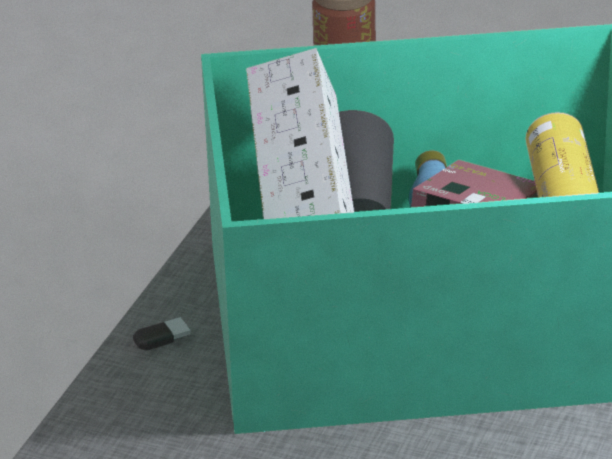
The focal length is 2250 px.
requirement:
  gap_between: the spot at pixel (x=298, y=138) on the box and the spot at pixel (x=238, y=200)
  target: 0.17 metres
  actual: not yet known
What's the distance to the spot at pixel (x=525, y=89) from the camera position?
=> around 2.18 metres
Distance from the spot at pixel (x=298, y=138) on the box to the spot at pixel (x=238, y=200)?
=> around 0.24 metres
